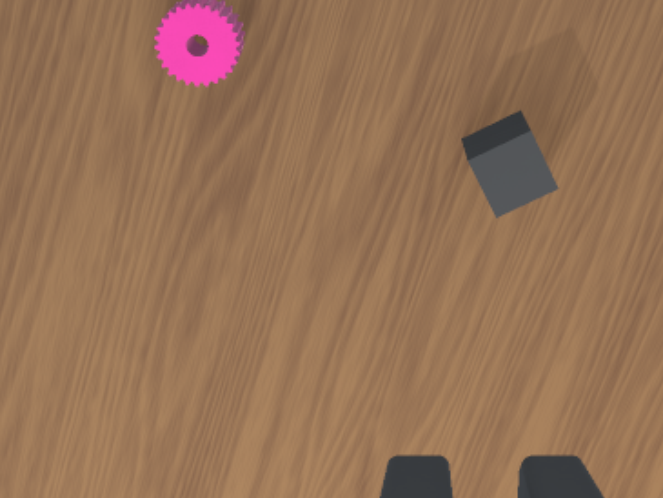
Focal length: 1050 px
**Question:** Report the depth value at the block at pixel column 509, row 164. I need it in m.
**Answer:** 0.42 m

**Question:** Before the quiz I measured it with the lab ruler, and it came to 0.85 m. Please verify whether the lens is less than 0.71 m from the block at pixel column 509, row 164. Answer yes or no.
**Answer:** No

